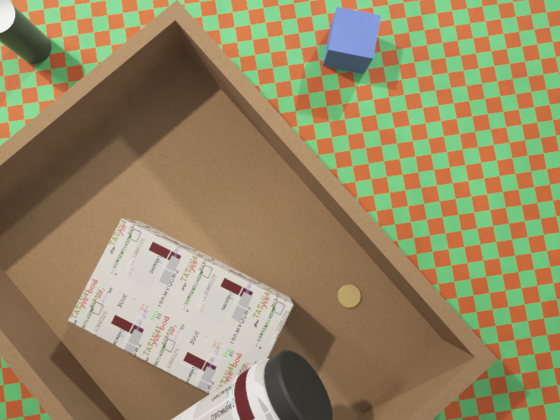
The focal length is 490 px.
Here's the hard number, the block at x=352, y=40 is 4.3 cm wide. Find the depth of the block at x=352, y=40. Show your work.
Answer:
True span = 4.3 cm, as given
Edge pixels: (329, 36), (374, 45)
Span in the image = √((374 − 329)² + (45 − 36)²) = 46 px
Depth = focal length × true span / span in the image = 490 × 4.3 / 46 = 45.8 cm
